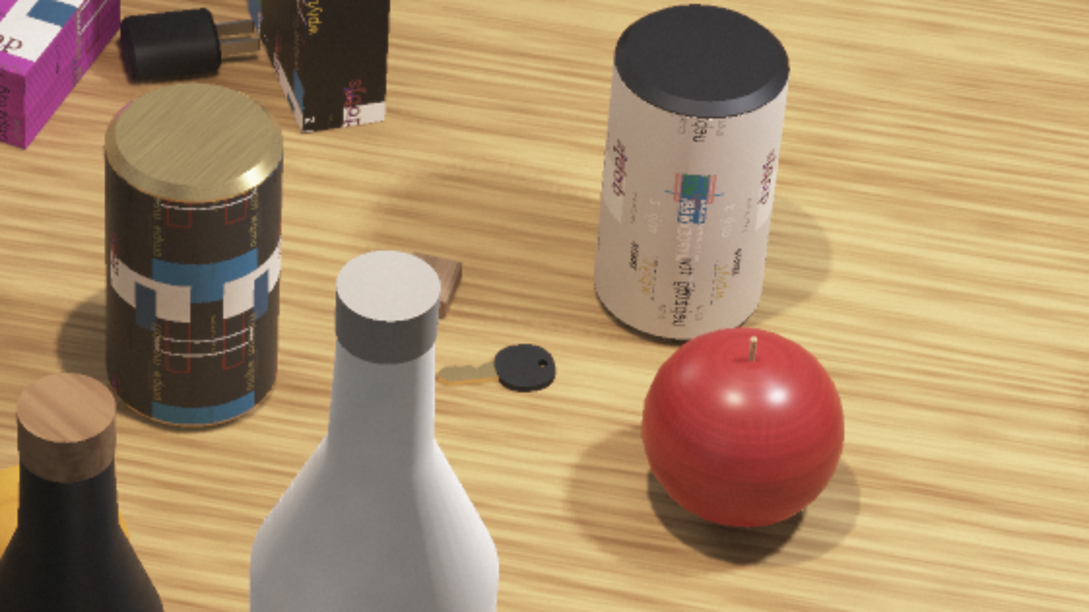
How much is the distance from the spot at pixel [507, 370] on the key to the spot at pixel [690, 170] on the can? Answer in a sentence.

That's roughly 0.11 m.

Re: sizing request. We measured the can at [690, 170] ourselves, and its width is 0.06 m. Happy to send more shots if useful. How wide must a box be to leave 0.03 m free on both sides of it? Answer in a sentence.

That comes to 0.12 m.

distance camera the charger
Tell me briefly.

Depth: 1.59 m.

